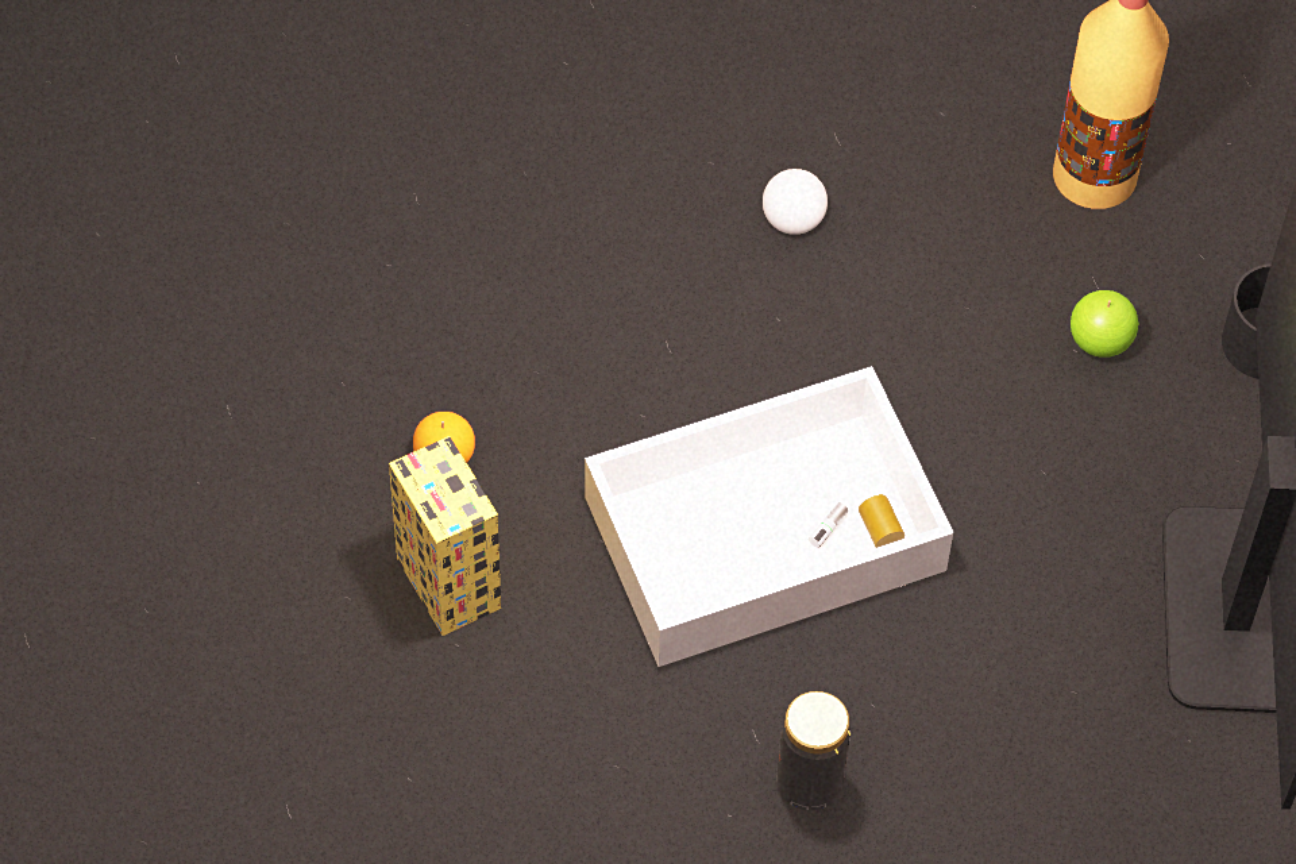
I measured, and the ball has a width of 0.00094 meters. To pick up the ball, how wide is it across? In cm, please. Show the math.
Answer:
0.00094 meters can't be right, so I'll go by the picture.
Distance from the camera ≈ 365.4 cm
Edges: (772, 224), (817, 179)
Size in the image = sqrt((817 - 772)^2 + (224 - 179)^2) = 64 px
Focal length ≈ 3600 px
Physical size = distance from the camera * size in the image / focal length = 365.4 * 64 / 3600 = 6.5 cm
